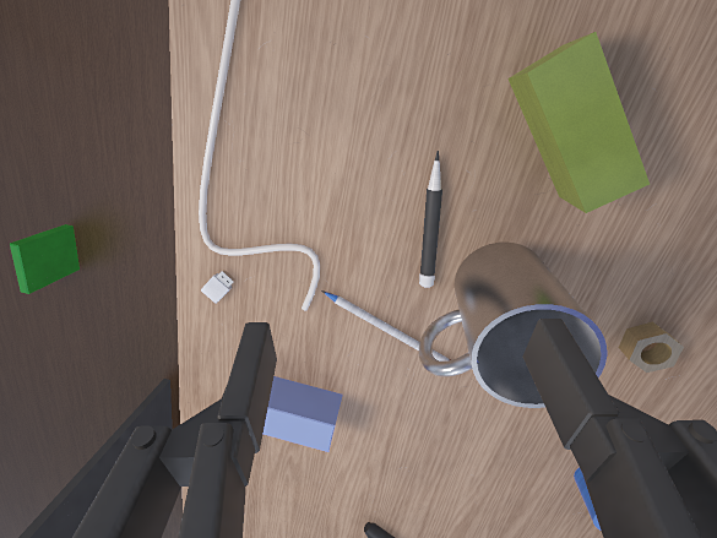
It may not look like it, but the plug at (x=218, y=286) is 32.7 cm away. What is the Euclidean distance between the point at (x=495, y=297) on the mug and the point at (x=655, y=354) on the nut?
18.1 cm
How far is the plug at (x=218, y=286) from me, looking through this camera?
32.7 cm
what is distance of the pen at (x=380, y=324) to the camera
32.1 cm
